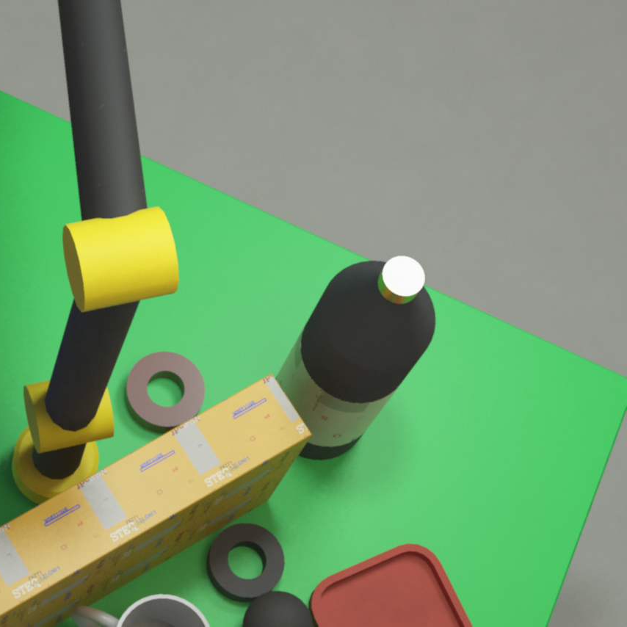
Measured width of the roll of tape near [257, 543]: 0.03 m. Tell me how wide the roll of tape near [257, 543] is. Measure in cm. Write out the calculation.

Real size = 3.0 cm, as given
Answer: 3.0 cm
